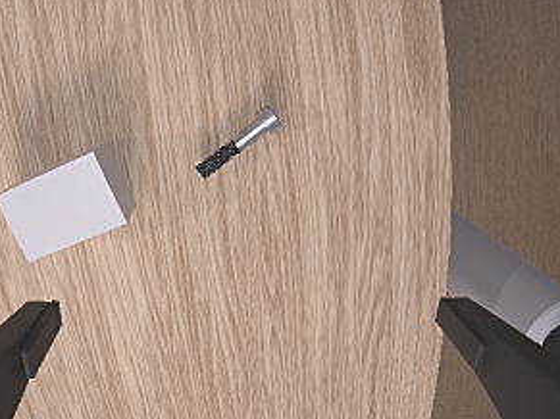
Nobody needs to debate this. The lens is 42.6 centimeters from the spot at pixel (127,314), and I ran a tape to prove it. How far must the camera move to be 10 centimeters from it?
32.6 centimeters
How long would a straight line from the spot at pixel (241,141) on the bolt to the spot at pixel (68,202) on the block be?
14.3 centimeters
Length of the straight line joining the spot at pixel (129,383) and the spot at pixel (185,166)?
23.5 centimeters
